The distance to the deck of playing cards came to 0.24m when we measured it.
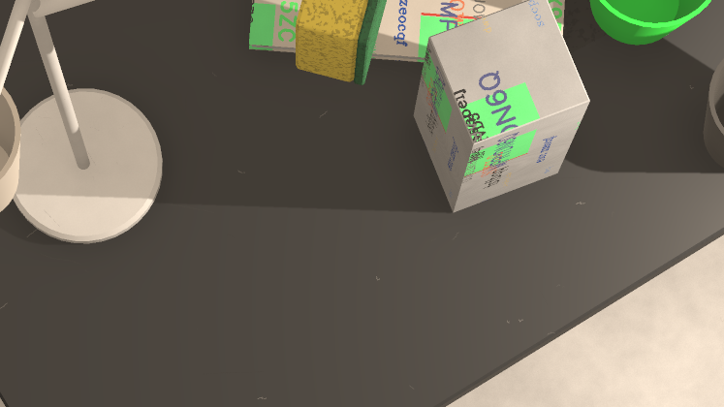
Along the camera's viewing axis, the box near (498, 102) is 1.65m out.
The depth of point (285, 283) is 1.83m.
